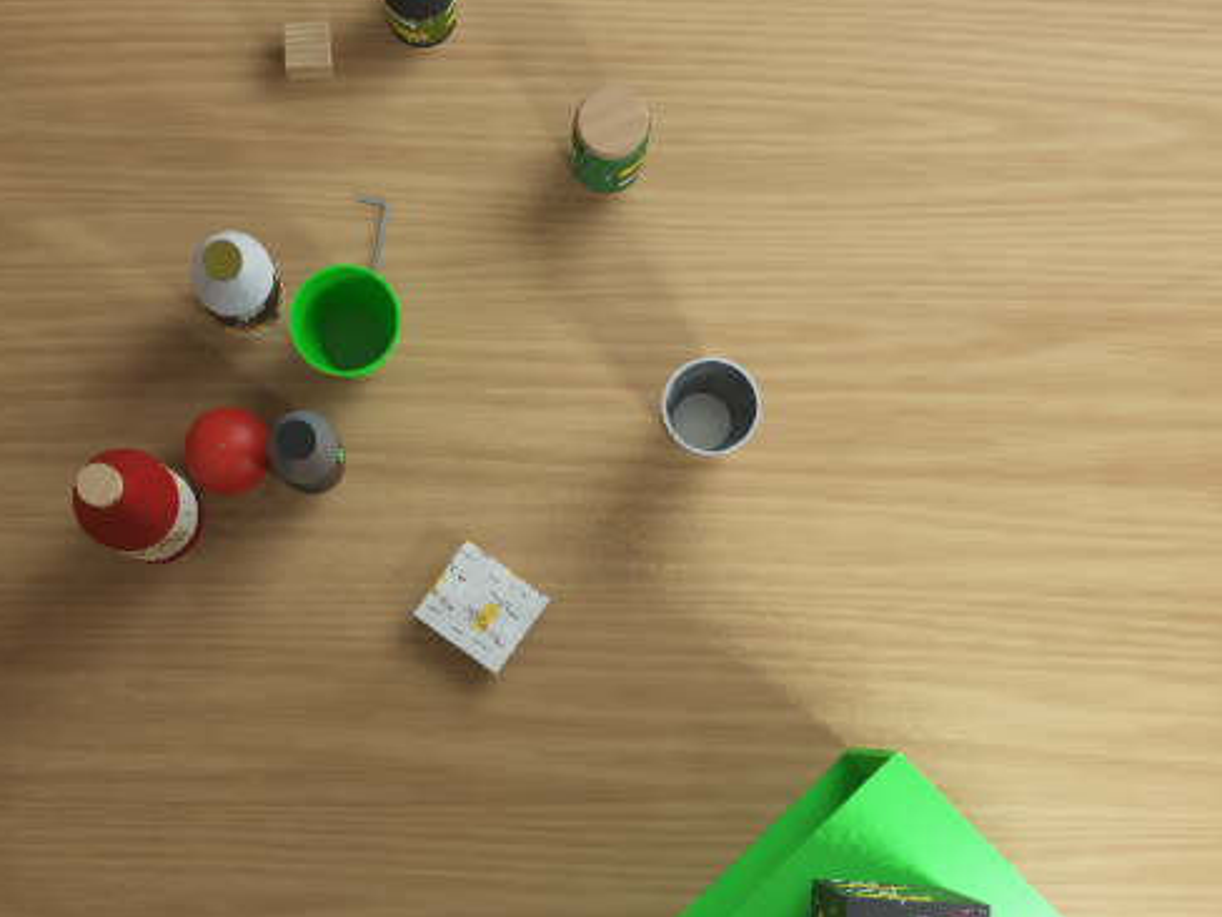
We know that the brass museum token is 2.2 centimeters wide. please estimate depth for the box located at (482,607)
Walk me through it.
Physical size ≈ 8.3 cm
Opposite edges: (439, 577), (522, 637)
Apparent size = √((522 − 439)² + (637 − 577)²) = 102 px
Focal length ≈ 2520 px
Depth = focal length × physical size / apparent size = 2520 × 8.3 / 102 = 205.1 cm
